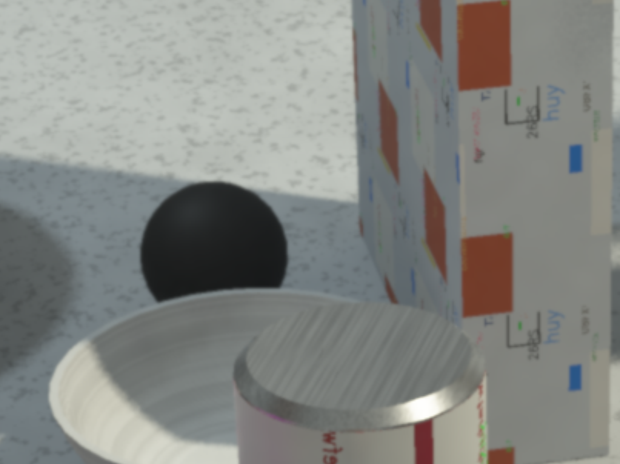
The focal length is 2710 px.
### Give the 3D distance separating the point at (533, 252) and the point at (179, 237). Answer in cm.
16cm

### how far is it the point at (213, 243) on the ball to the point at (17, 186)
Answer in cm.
18cm

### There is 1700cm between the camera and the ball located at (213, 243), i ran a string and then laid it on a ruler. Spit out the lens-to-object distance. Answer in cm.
That 1700cm doesn't fit this picture. I'd estimate 101cm.

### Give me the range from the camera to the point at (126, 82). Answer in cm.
127cm

